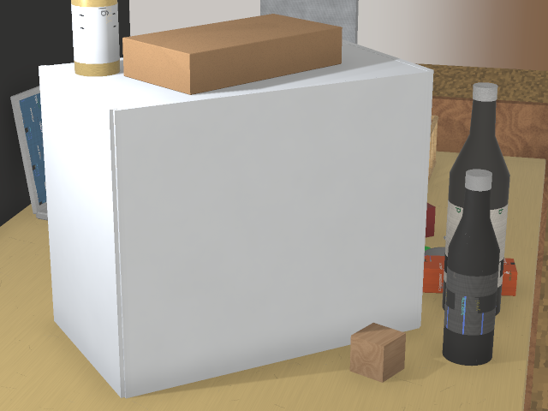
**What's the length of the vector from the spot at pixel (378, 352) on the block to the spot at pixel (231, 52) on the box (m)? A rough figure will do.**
0.4 m

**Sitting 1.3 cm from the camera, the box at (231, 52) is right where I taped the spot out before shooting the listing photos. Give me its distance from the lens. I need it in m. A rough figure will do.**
Roughly 1.3 m. The 1.3 cm figure must have the wrong number or unit.

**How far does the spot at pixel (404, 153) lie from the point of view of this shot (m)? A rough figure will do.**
Somewhere near 1.4 m.

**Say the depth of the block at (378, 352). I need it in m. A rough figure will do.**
Around 1.4 m.

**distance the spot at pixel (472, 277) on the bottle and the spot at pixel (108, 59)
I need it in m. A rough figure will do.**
~0.5 m

